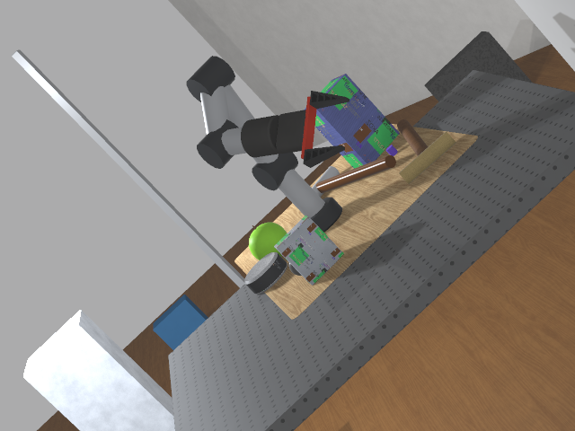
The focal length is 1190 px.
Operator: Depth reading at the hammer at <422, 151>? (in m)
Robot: 2.09 m.
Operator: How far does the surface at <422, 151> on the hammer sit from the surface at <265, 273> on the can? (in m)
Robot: 0.38 m.
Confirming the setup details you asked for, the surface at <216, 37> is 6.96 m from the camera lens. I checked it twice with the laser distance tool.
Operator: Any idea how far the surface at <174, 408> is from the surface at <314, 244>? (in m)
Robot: 0.37 m.
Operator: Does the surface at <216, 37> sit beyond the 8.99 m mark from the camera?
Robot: No.
